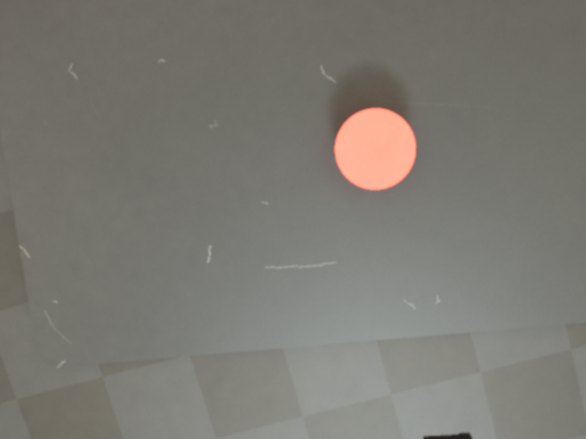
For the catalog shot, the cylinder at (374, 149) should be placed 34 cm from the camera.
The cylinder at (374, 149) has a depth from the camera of 31 cm.
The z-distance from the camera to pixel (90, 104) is 34 cm.
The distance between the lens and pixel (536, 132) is 33 cm.
